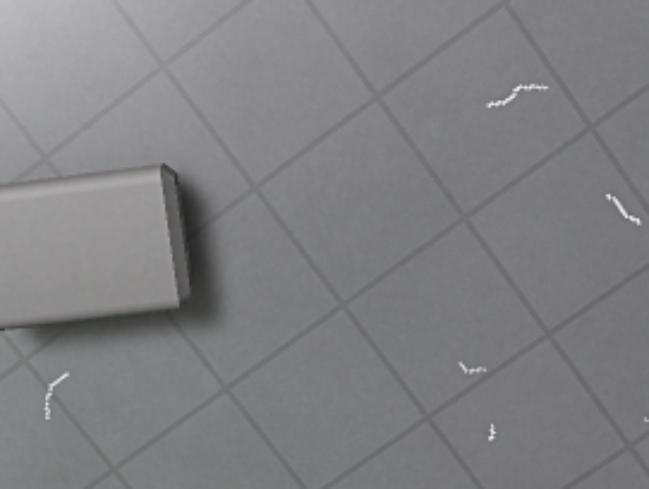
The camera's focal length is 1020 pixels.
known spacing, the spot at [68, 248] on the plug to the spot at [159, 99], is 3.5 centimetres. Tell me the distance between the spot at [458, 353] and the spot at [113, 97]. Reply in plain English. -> In the real scene, the spot at [458, 353] and the spot at [113, 97] are separated by 8.8 centimetres, point to point.
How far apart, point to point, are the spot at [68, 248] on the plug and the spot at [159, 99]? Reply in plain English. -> A string stretched from the spot at [68, 248] on the plug to the spot at [159, 99] would measure 3.5 centimetres.
